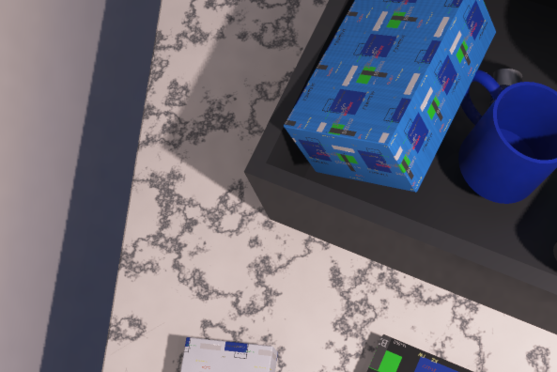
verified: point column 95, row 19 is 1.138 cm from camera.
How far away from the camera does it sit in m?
It looks closer to 1.138 metres, so I'd double-check that 1.138 cm.
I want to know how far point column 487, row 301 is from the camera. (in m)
approximately 0.852 metres
